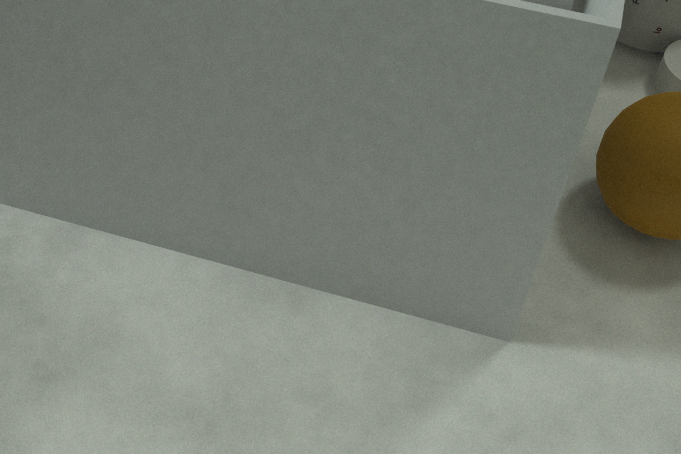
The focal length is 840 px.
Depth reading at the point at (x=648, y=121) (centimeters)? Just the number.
39.1
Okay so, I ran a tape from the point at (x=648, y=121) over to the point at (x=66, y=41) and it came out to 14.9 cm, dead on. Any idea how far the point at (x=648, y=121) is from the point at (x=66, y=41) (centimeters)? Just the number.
14.9
